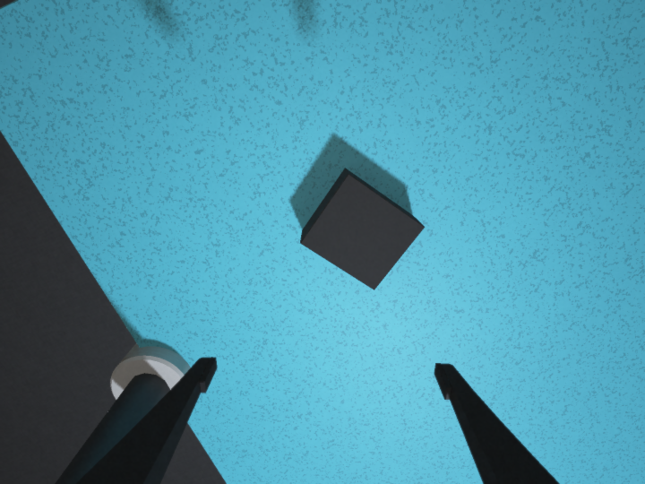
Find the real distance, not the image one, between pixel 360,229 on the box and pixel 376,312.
About 121 millimeters.
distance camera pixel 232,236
About 359 millimeters.
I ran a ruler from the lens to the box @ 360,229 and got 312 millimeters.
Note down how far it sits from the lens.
312 millimeters.
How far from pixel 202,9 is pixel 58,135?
About 178 millimeters.
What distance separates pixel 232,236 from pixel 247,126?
About 110 millimeters.
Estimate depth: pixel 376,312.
About 388 millimeters.
